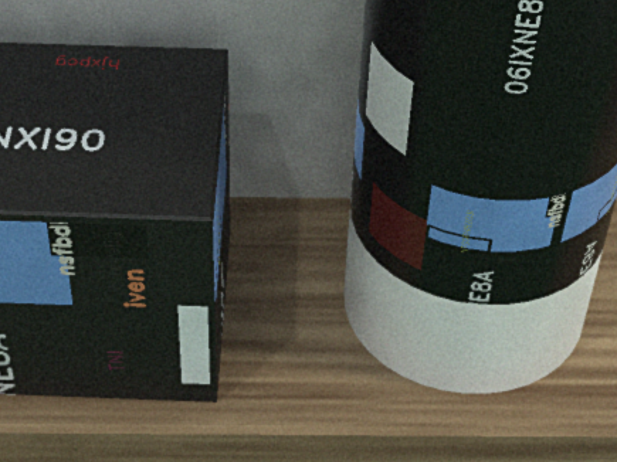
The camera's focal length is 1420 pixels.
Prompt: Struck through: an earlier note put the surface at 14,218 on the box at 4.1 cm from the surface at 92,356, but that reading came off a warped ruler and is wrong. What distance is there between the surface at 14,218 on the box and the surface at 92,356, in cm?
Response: 5.8

